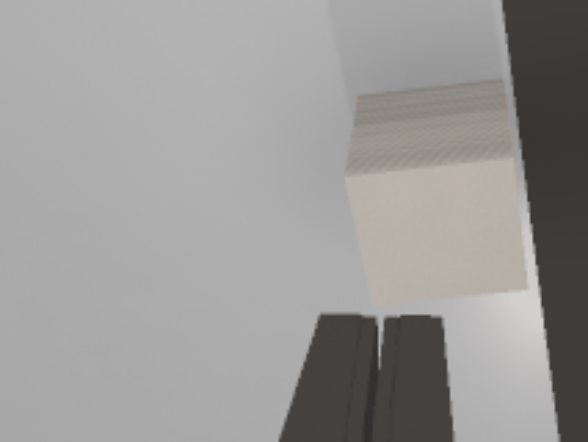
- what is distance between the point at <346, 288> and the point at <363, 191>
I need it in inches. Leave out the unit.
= 2.6
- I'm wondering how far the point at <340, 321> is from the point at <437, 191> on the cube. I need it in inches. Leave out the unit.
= 2.2
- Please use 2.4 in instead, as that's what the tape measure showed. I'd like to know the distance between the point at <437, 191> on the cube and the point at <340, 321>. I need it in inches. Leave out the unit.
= 2.4
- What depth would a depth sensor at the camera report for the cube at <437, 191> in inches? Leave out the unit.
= 8
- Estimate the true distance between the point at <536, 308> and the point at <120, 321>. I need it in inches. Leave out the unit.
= 4.9
